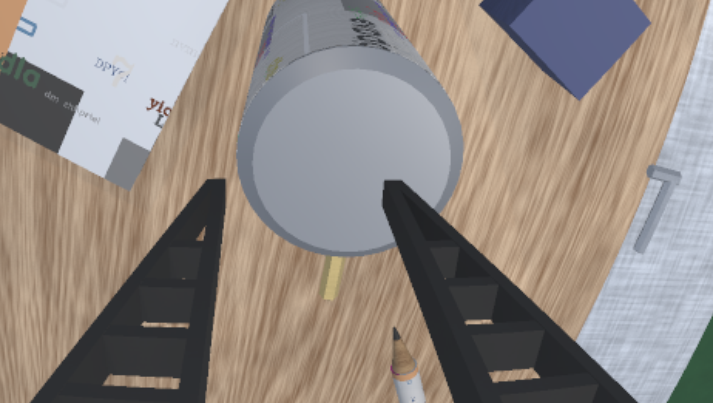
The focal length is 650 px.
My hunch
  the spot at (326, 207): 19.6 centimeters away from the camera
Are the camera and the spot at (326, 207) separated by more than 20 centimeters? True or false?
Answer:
false
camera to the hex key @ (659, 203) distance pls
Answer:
The camera is 31.1 centimeters from the hex key @ (659, 203).
